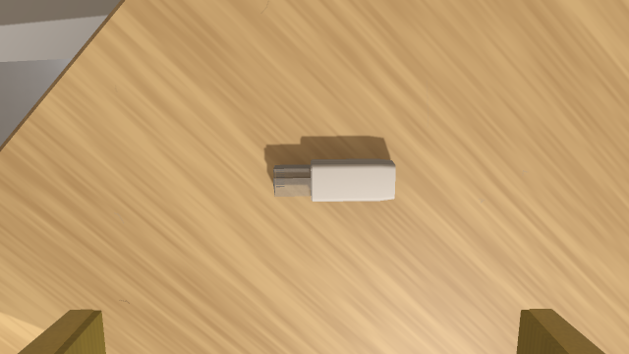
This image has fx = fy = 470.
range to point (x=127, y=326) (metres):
0.217
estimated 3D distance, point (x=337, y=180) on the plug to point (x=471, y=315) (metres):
0.094
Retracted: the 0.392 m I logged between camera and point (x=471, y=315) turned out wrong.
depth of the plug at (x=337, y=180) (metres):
0.188
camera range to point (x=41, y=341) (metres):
0.086
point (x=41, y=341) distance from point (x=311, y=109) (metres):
0.129
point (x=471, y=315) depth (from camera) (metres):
0.217
